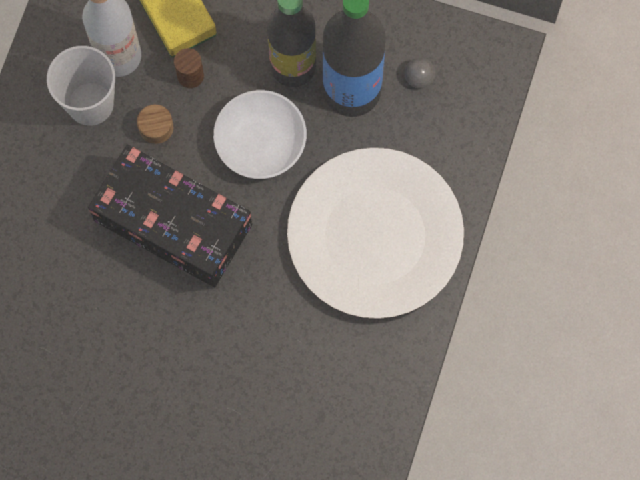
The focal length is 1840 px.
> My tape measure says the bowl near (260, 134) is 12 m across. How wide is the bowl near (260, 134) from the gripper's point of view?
Roughly 12 centimetres. The 12 m figure must have the wrong number or unit.
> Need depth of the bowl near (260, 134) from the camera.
Around 238 centimetres.
